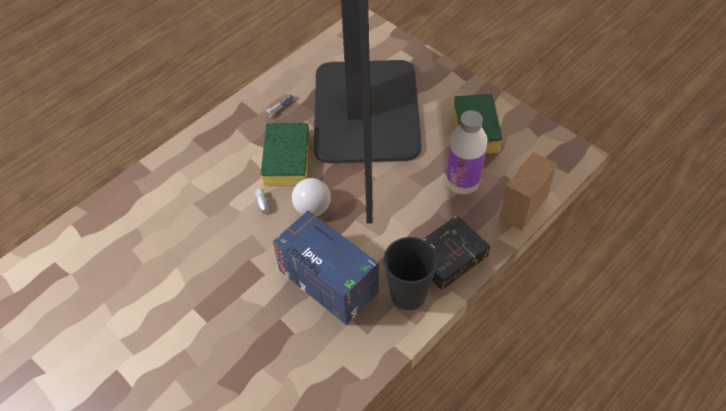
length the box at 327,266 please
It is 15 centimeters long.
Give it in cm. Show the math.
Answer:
Real span = 15.0 cm, as given
No estimate is needed, so the answer is 15.0 cm.
